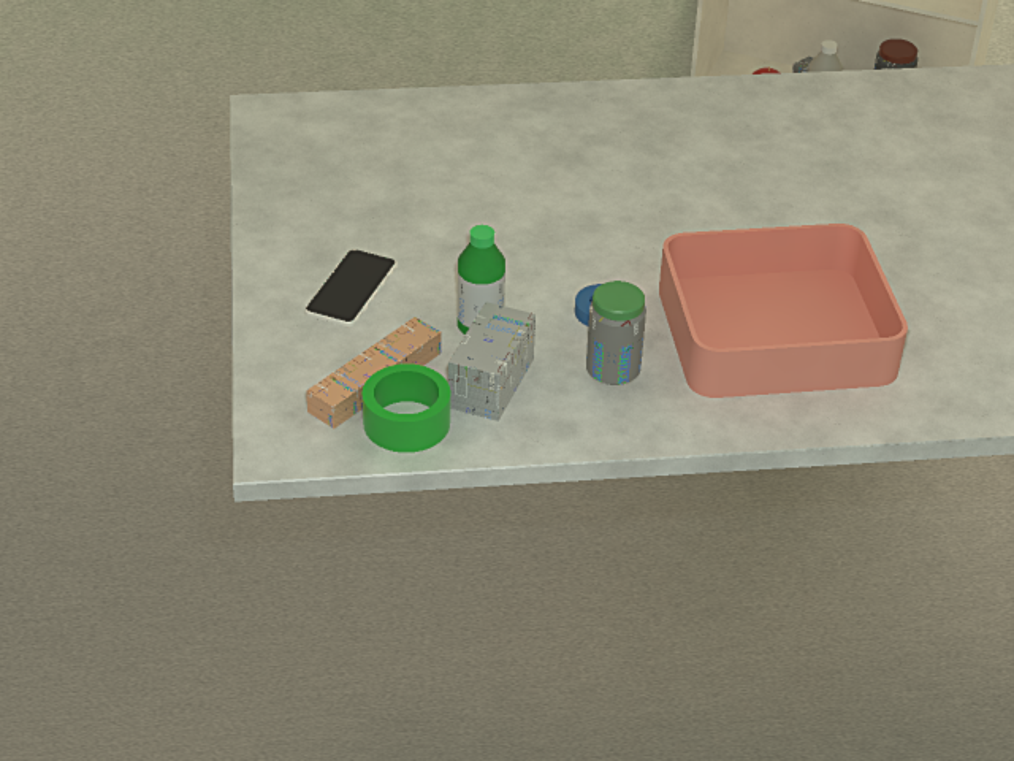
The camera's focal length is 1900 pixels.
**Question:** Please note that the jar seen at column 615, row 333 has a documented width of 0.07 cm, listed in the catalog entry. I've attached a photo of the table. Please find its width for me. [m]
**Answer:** 0.07 cm can't be right. It looks like about 0.07 metres.

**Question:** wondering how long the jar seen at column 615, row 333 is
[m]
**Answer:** 0.13 metres.

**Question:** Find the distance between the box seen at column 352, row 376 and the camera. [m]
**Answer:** 2.24 metres.

